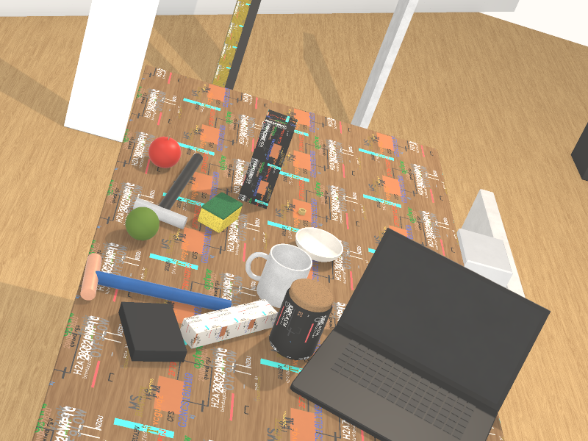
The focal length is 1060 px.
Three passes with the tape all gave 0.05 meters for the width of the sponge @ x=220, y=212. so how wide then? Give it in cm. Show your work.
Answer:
Physical size = 5.0 cm (as stated)
So the width is 5.0 cm.
